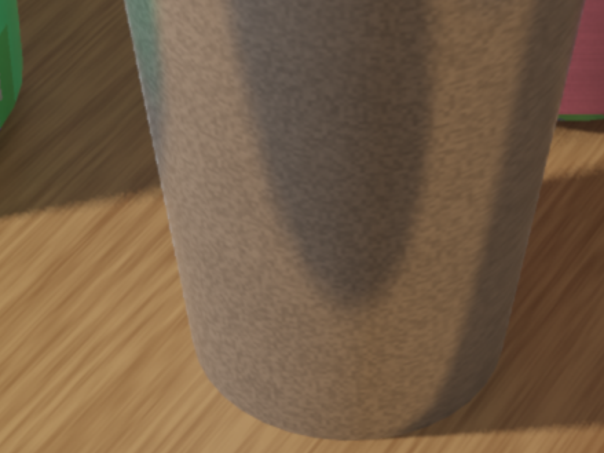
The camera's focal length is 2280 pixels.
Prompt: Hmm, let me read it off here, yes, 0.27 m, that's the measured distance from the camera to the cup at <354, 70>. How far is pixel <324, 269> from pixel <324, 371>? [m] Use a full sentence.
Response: Measured point to point, pixel <324, 269> and pixel <324, 371> are 0.021 meters apart.

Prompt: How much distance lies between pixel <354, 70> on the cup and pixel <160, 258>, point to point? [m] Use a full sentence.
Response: The Euclidean distance from pixel <354, 70> on the cup to pixel <160, 258> measures 0.09 meters.

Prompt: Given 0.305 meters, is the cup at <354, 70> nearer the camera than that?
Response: yes

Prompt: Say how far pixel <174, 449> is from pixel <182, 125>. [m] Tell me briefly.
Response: From pixel <174, 449> to pixel <182, 125> it is 0.054 meters.

